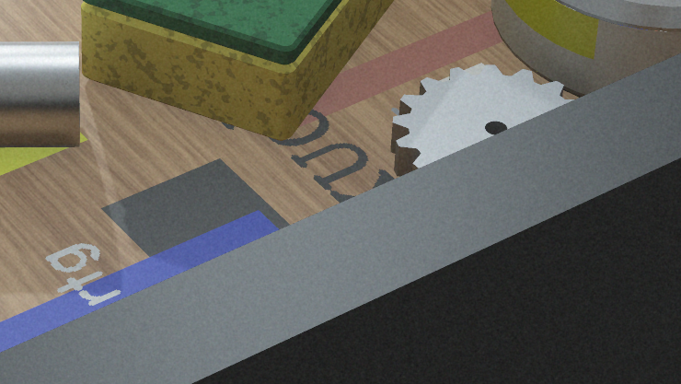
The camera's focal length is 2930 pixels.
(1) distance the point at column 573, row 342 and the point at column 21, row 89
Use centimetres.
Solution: Just about 30.1 centimetres.
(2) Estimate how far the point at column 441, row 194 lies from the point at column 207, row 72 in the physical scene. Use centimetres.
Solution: About 31.7 centimetres.
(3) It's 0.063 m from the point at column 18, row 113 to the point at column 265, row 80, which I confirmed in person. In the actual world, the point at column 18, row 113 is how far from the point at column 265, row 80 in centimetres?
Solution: It comes to 6.3 centimetres.
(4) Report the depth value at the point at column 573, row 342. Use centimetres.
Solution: That's 45.9 centimetres.
